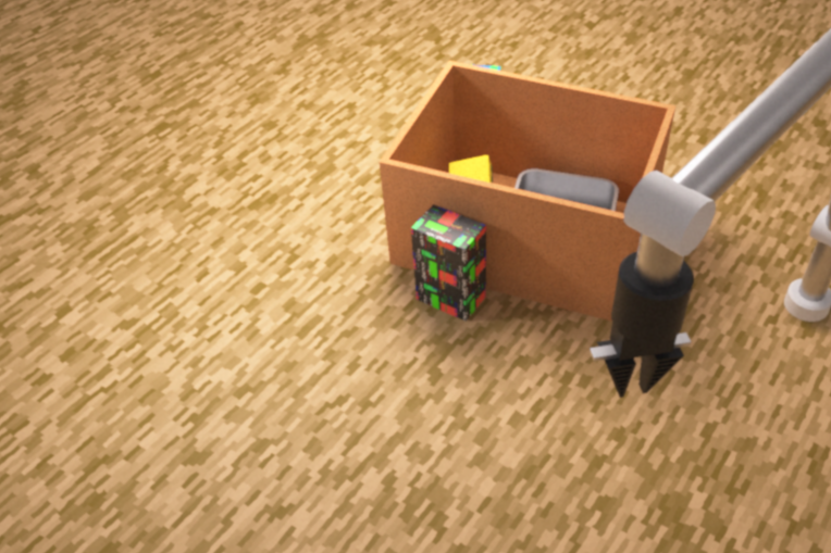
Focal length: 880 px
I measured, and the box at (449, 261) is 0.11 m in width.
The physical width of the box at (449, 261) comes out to 0.11 m.
